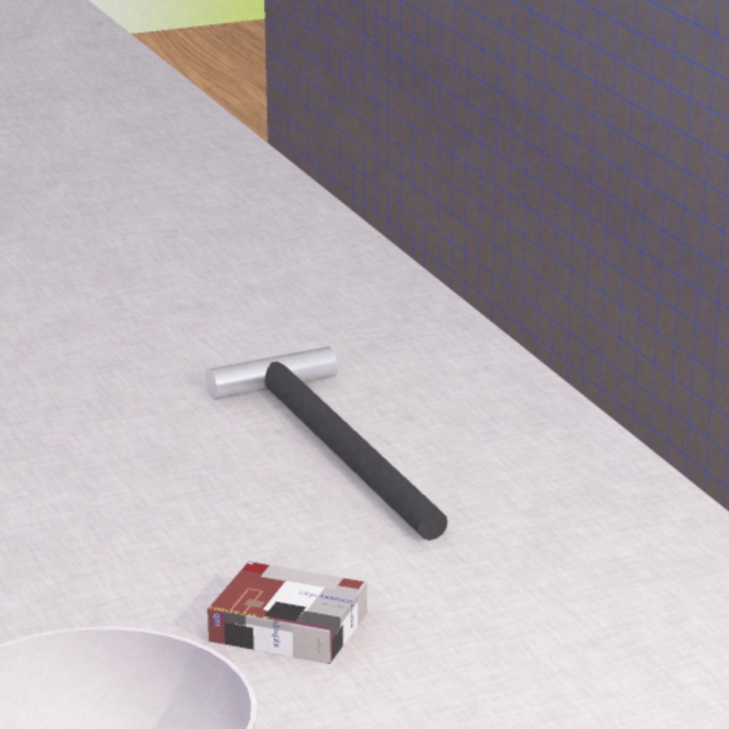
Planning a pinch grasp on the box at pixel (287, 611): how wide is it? It's about 0.1 m across.
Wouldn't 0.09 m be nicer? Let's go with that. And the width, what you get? My estimate is 0.1 m.
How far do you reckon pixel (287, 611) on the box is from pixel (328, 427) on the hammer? approx 0.3 m
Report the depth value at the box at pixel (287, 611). Close to 1.6 m.
